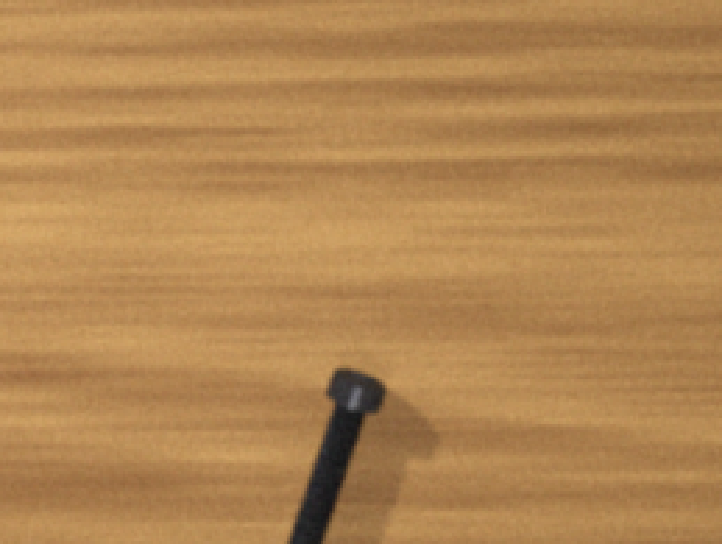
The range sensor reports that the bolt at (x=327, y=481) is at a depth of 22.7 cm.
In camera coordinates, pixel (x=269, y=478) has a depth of 23.4 cm.
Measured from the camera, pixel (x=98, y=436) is 22.9 cm away.
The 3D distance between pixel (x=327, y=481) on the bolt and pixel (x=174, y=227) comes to 5.5 cm.
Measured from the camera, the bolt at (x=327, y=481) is 22.7 cm away.
